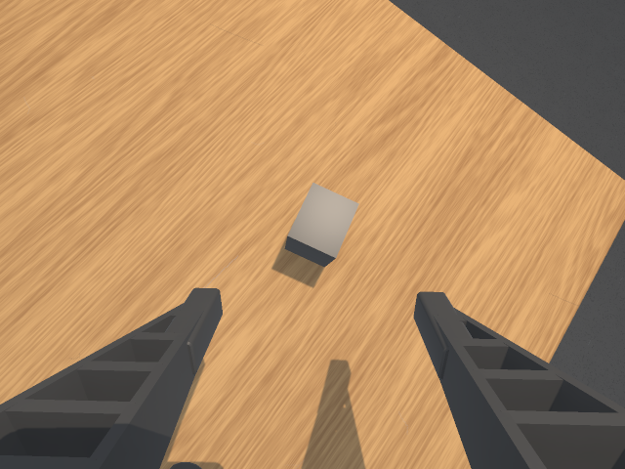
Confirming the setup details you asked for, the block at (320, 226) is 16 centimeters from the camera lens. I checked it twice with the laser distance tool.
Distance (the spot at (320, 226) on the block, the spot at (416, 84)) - 14 centimeters
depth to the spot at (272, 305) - 18.3 centimeters
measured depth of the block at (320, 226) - 16 centimeters
